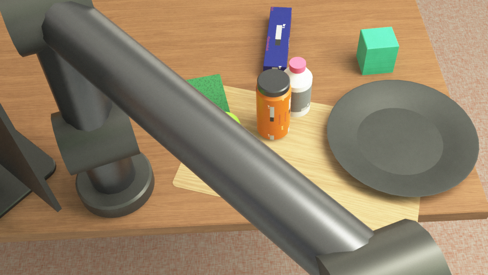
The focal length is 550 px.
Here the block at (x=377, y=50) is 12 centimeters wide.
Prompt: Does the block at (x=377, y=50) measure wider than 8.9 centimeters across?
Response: Yep

